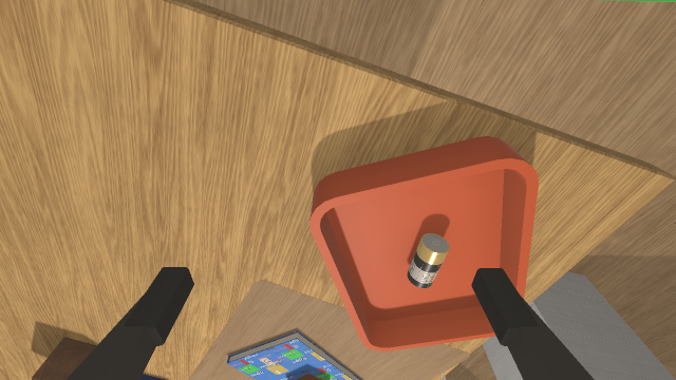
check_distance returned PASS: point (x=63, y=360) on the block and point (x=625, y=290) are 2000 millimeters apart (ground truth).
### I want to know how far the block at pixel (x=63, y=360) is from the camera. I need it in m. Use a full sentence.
The distance between the lens and the block at pixel (x=63, y=360) is 0.303 meters.

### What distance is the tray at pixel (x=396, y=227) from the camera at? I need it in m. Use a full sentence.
The range from the camera to the tray at pixel (x=396, y=227) is 0.222 meters.

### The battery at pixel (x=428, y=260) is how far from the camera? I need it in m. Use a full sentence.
The camera is separated from the battery at pixel (x=428, y=260) by 0.213 meters.

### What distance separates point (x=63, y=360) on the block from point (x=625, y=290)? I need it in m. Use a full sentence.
A straight line from point (x=63, y=360) on the block to point (x=625, y=290) would be 2 meters long.

